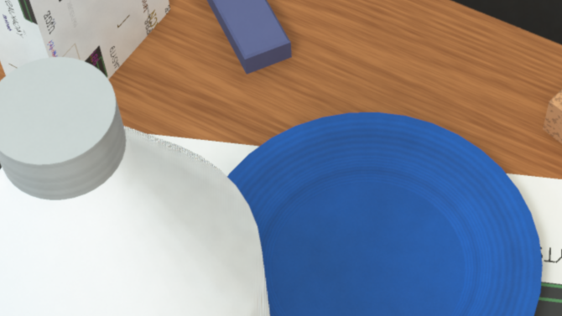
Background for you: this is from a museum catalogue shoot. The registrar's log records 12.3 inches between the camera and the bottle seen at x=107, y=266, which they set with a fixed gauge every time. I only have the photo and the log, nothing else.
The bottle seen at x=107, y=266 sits 12.3 inches from the camera.
